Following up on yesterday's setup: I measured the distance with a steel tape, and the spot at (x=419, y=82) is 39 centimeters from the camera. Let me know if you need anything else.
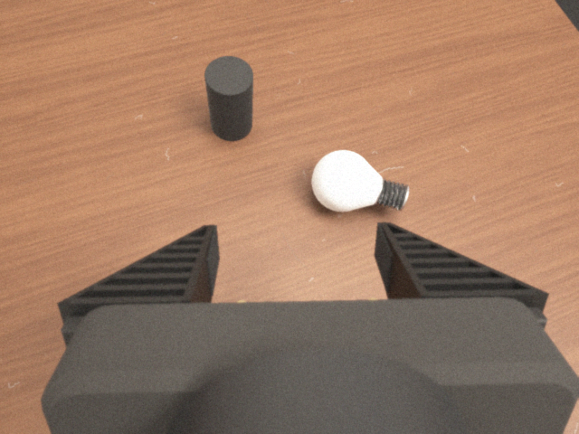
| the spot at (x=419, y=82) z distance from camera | 39 centimeters. |
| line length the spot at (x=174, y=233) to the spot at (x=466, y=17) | 32 centimeters. |
